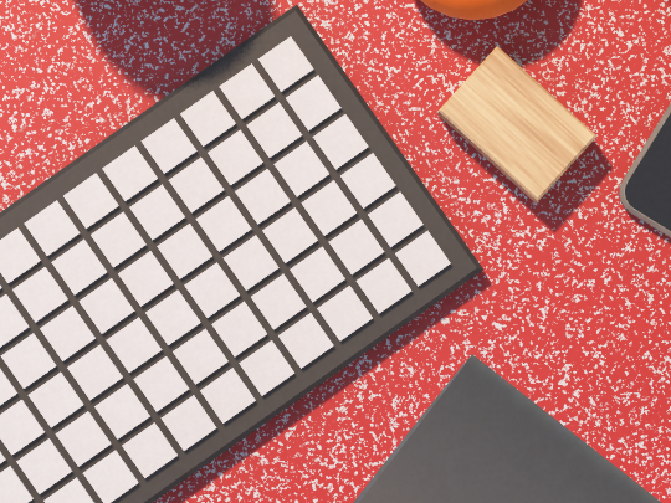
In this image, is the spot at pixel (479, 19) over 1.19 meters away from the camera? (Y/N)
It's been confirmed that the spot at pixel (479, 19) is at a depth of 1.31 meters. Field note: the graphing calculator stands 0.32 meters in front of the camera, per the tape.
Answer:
Y
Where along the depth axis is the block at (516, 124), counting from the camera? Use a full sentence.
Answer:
Relative to the camera, the block at (516, 124) sits at a depth of 1.31 meters.
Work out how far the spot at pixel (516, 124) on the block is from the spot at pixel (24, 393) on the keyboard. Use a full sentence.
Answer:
A straight line from the spot at pixel (516, 124) on the block to the spot at pixel (24, 393) on the keyboard would be 0.18 meters long.
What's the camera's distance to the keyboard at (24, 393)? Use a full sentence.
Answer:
Measured from the camera, the keyboard at (24, 393) is 1.32 meters away.
